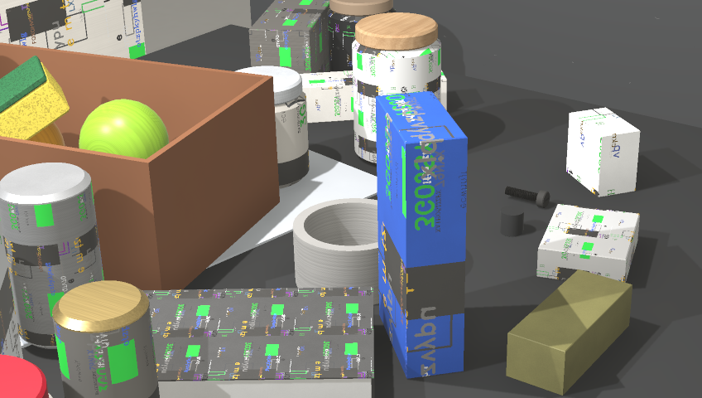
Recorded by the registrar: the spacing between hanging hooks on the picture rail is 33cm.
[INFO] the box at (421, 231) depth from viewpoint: 78cm.
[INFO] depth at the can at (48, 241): 82cm.
